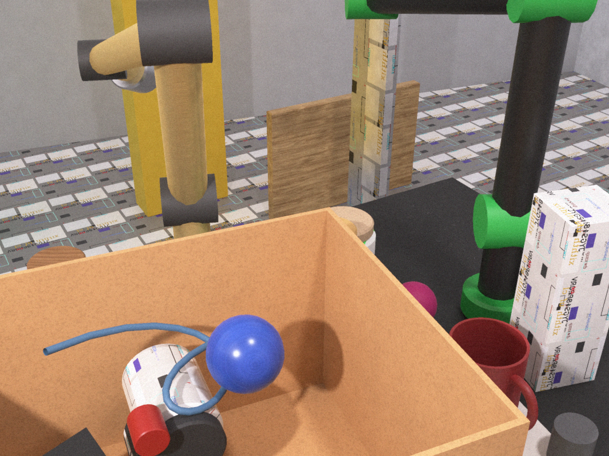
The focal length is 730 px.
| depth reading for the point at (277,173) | 102.2 inches. |
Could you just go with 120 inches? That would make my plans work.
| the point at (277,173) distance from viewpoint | 102.2 inches. |
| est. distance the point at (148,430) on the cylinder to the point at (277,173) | 82.3 inches. |
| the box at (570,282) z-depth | 28.5 inches. |
